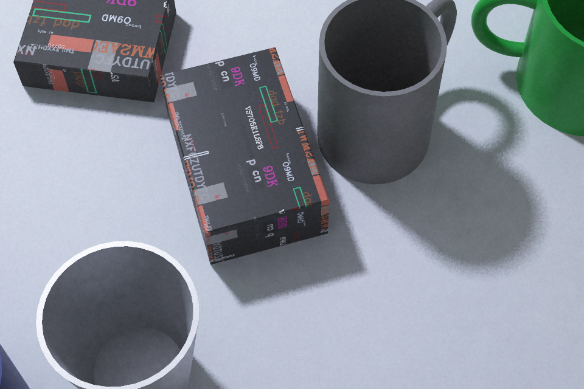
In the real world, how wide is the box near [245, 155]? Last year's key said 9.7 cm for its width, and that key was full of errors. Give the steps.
Depth ~ 67.1 cm
Edge pixels: (183, 171), (306, 136)
Size in pixels = sqrt((306 - 183)**2 + (171 - 136)**2) = 128 px
Focal length ~ 1120 px
Real size = depth * size in pixels / focal length = 67.1 * 128 / 1120 = 7.7 cm
